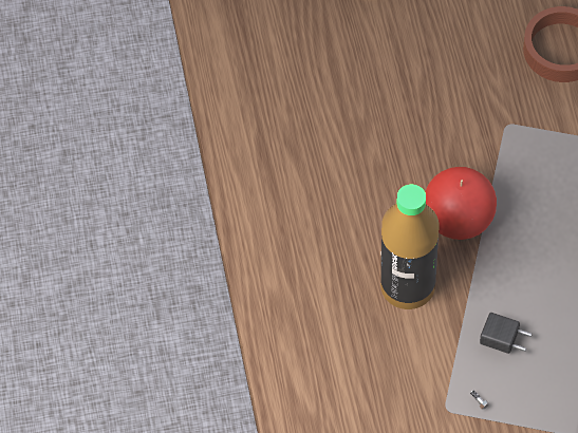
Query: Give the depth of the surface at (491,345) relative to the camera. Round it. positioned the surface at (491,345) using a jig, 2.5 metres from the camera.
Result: It's 2.5 metres, as stated.
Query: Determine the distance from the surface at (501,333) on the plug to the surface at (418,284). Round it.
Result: It comes to 0.1 metres.
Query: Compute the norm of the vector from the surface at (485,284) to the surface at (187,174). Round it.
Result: Straight line: 1 metre.
